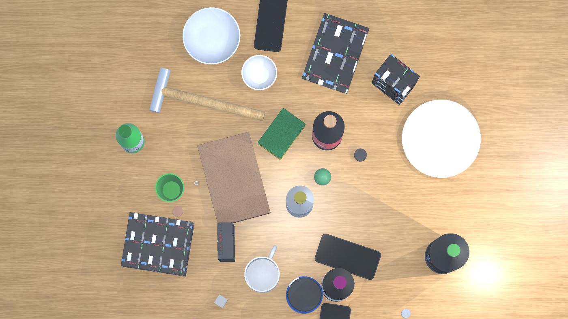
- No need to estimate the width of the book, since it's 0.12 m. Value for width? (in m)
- 0.12 m
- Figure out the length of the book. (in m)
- approximately 0.18 m
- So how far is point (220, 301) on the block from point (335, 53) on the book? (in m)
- approximately 0.68 m
